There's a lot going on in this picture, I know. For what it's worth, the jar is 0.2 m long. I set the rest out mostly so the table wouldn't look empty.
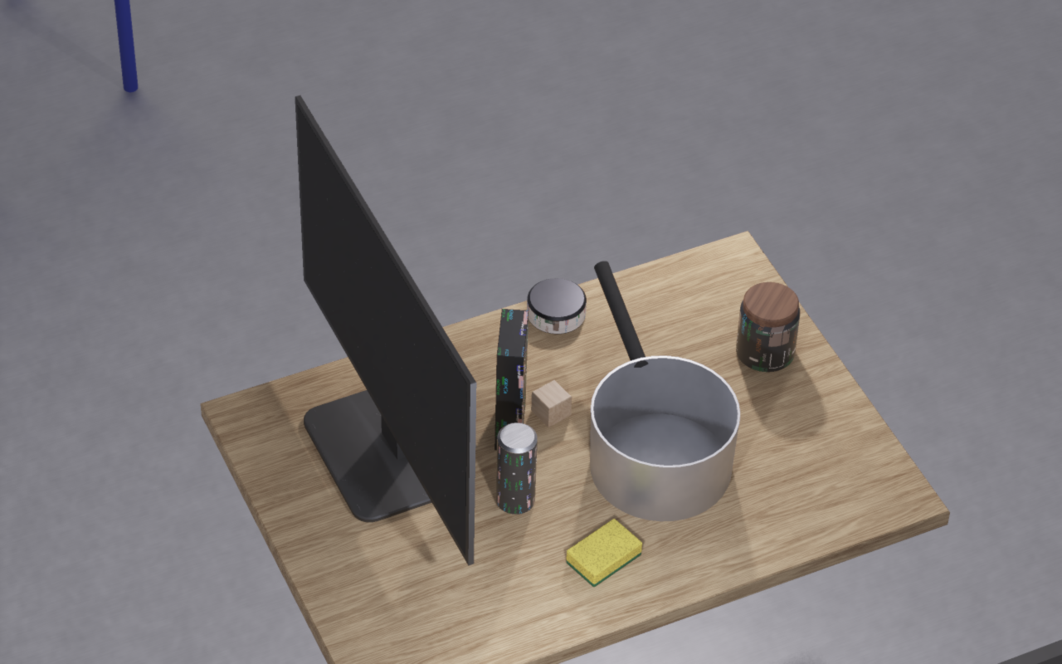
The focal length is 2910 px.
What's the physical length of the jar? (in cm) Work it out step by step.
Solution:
Real span = 20.0 cm, as given
Answer: 20.0 cm
